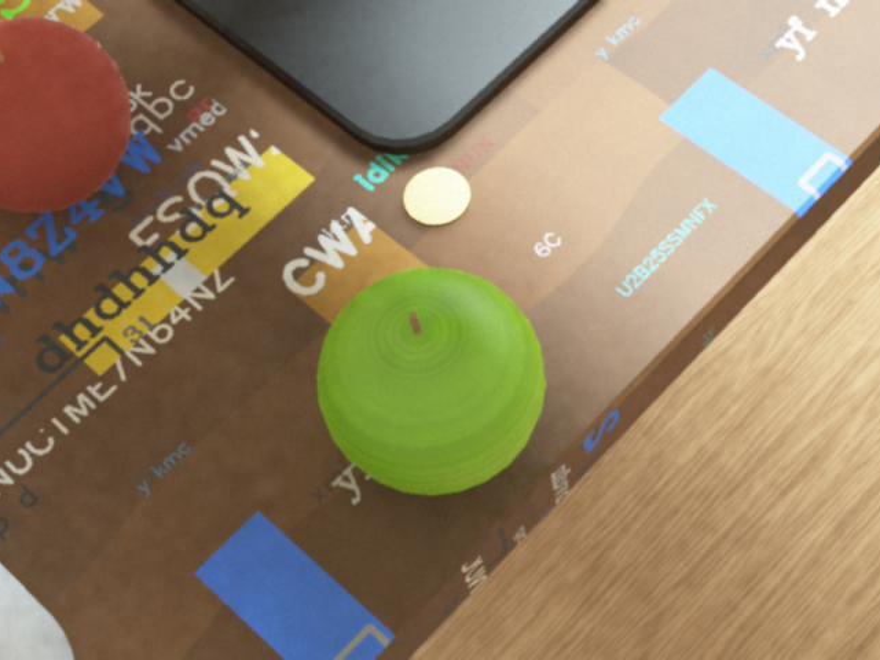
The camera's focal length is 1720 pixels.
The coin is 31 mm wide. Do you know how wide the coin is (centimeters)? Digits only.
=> 3.1
